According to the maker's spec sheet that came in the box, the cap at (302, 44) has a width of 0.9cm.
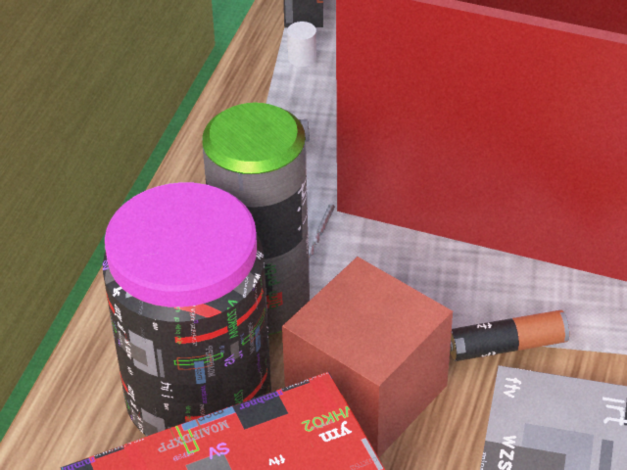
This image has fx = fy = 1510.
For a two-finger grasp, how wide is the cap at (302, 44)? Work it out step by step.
Physical size ≈ 0.9 cm (as stated)
There's nothing to calculate: the width is 0.9 cm.
